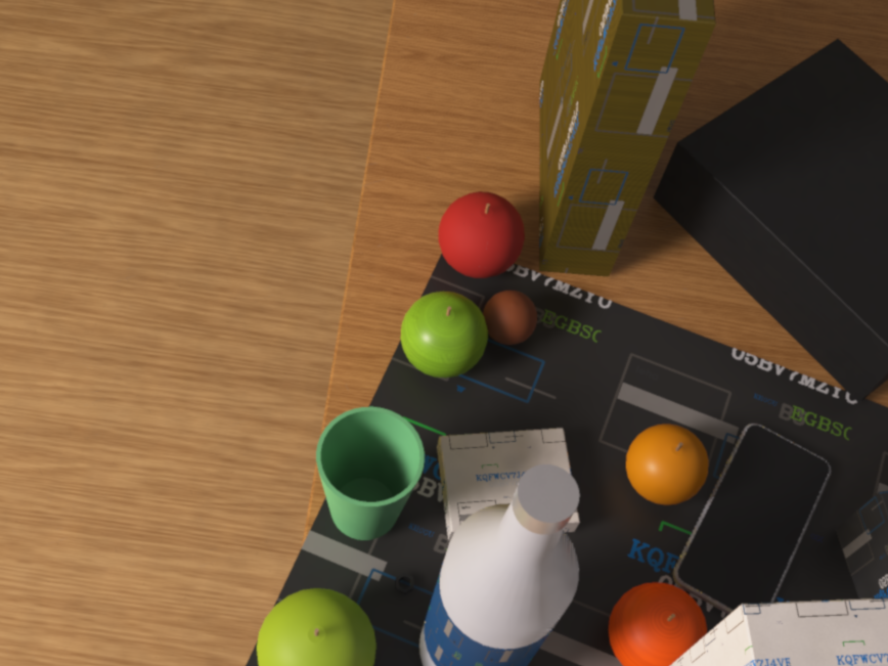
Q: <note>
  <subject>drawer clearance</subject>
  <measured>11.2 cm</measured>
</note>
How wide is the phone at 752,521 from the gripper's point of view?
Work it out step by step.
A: Depth ≈ 88.6 cm
Endpoints: (708, 501), (797, 546)
Span in pixels = √((797 − 708)² + (546 − 501)²) = 100 px
Focal length ≈ 1180 px
Physical span = depth × span in pixels / focal length = 88.6 × 100 / 1180 = 7.5 cm
